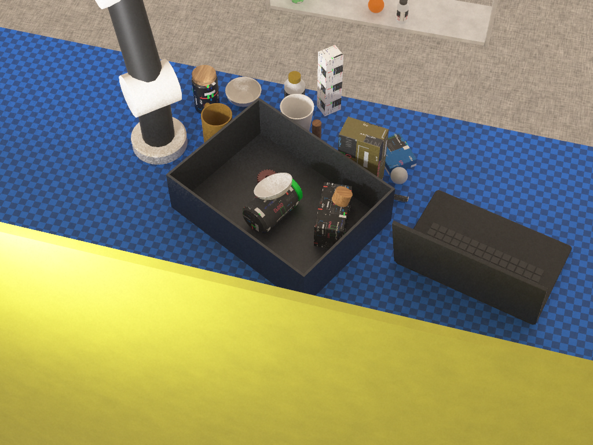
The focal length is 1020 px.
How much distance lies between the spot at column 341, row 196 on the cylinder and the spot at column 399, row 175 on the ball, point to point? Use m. 0.2 metres
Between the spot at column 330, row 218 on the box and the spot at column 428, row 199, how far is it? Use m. 0.26 metres
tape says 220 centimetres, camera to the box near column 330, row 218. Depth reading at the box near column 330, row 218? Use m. 2.2 metres
